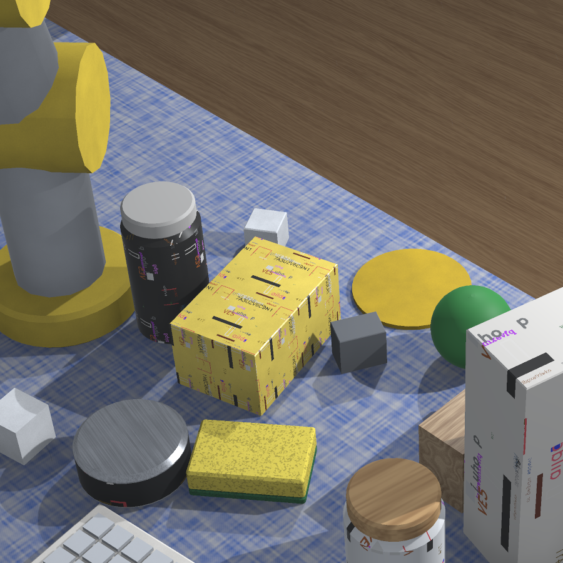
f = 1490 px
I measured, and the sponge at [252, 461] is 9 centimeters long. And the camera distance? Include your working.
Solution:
Actual size = 9.0 cm (given)
Edges: (191, 456), (313, 465)
Apparent size = √((313 − 191)² + (465 − 456)²) = 122 px
Distance from the camera = focal length × actual size / apparent size = 1490 × 9.0 / 122 = 109.9 cm
